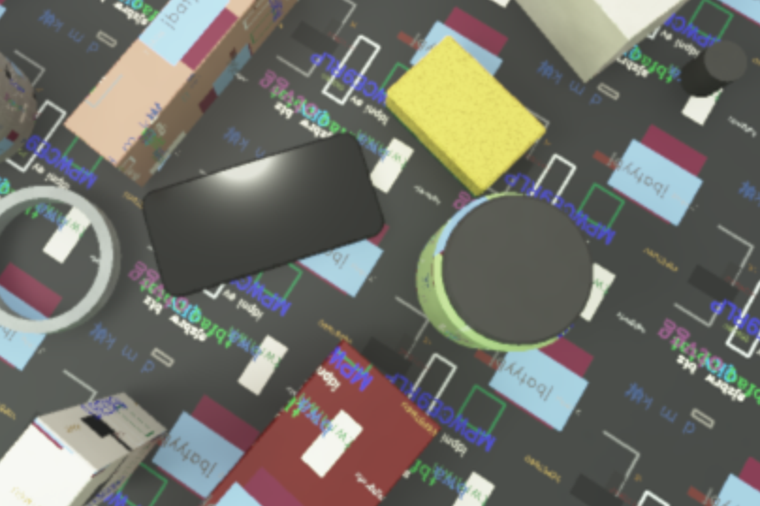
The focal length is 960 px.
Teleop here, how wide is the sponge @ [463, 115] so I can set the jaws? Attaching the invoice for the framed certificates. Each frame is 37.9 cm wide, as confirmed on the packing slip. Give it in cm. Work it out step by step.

Depth ~ 59.9 cm
Opposite edges: (414, 67), (510, 163)
Span in pixels = sqrt((510 - 414)**2 + (163 - 67)**2) = 136 px
Physical span = depth * span in pixels / focal length = 59.9 * 136 / 960 = 8.5 cm
